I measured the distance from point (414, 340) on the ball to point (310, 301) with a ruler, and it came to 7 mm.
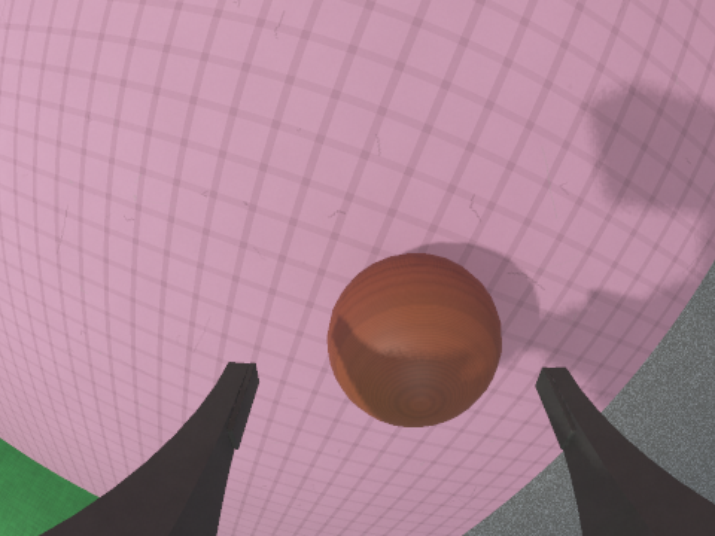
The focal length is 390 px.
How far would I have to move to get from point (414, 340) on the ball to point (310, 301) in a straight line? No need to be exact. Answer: Roughly 7 centimetres. The 7 mm figure must have the wrong number or unit.
